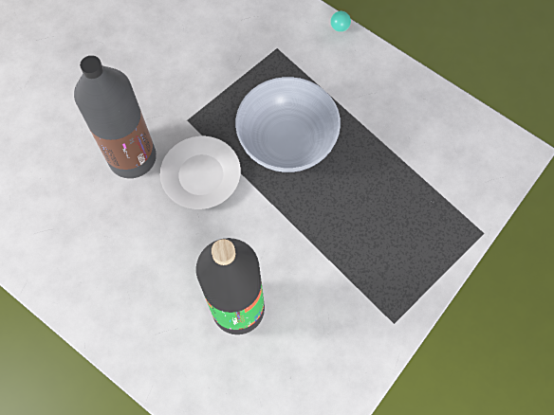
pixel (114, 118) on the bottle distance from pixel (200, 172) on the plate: 0.24m
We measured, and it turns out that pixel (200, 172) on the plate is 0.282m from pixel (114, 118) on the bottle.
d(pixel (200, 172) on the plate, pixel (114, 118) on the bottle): 0.282m
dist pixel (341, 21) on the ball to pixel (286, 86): 0.215m
